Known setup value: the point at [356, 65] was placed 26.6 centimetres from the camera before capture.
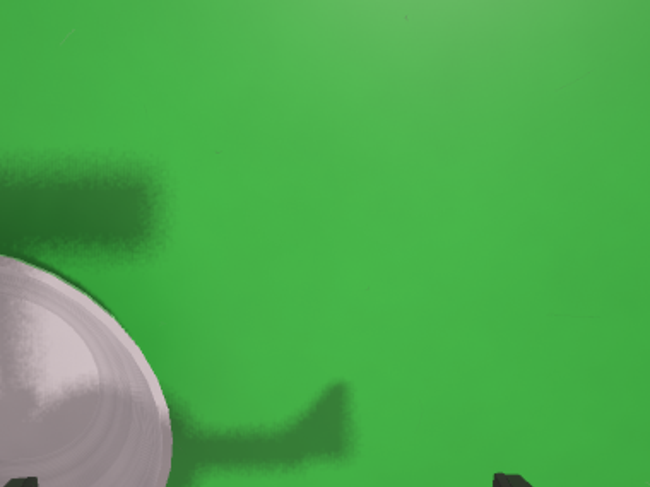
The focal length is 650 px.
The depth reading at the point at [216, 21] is 25.4 centimetres.
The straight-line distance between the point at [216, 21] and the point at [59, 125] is 7.8 centimetres.
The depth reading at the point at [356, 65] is 26.6 centimetres.
